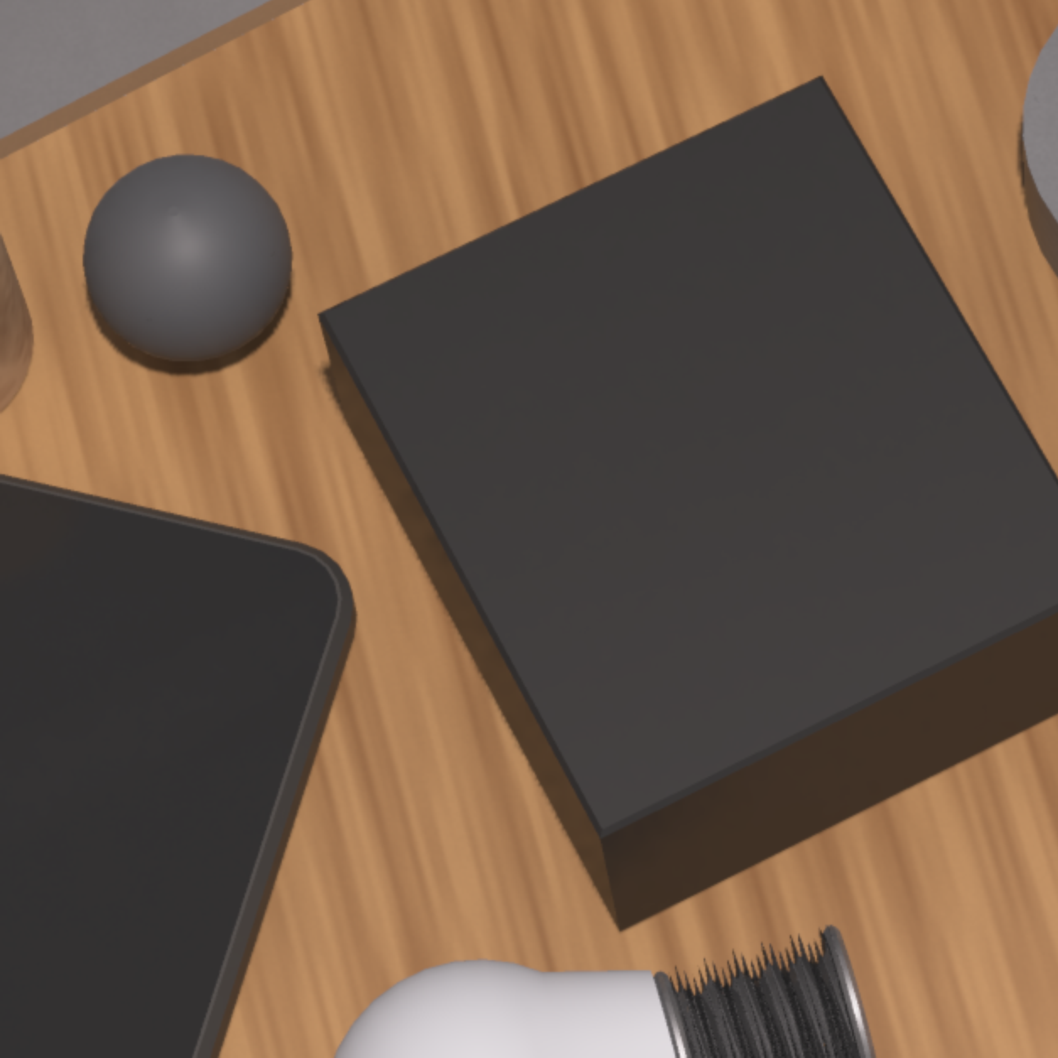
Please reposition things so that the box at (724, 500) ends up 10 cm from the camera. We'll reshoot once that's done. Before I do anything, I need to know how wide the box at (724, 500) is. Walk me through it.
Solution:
Distance from the camera ~ 88.4 cm
Opposite edges: (461, 636), (986, 354)
Apparent span = sqrt((986 - 461)**2 + (636 - 354)**2) = 596 px
Focal length ~ 6340 px
True span = distance from the camera * apparent span / focal length = 88.4 * 596 / 6340 = 8.3 cm
